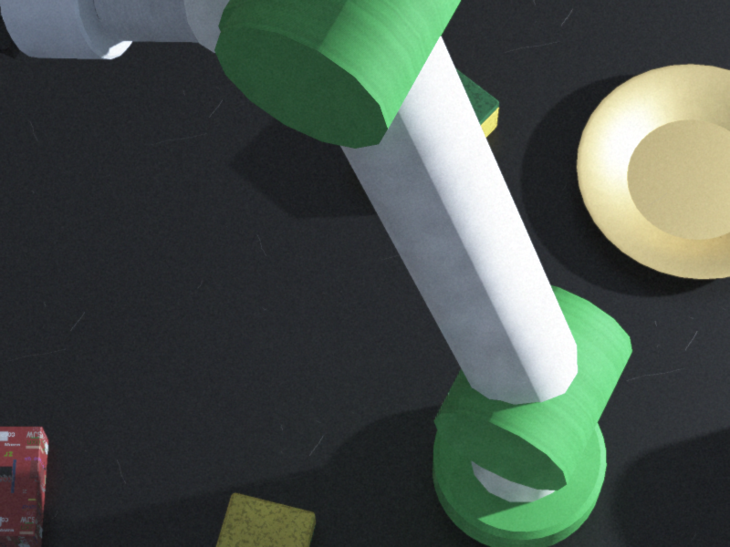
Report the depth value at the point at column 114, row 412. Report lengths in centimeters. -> 134.9
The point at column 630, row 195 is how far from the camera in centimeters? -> 140.6
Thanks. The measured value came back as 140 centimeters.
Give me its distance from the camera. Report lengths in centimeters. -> 140
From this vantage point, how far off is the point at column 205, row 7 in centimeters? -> 99.2
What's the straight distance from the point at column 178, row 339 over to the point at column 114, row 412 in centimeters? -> 6.6
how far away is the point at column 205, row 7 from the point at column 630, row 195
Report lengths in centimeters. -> 49
